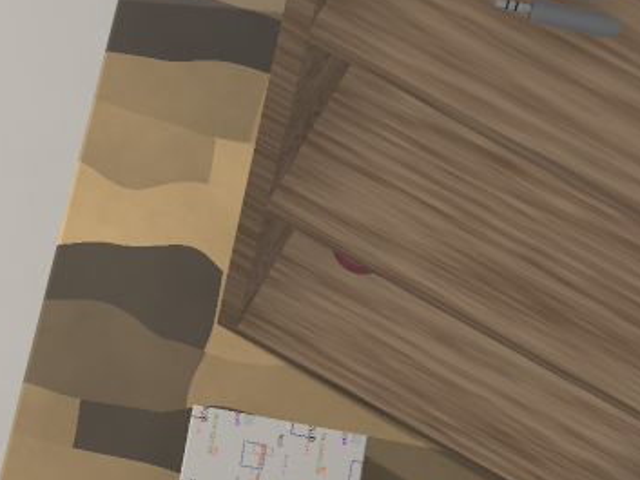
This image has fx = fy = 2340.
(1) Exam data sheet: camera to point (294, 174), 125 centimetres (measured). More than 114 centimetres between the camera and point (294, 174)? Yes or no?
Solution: Yes
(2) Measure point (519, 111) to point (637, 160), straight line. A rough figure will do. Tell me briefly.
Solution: Straight line: 6 centimetres.
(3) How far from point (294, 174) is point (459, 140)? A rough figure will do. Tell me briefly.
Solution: I get 9 centimetres.
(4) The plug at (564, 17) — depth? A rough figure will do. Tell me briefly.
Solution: The camera is 102 centimetres from the plug at (564, 17).
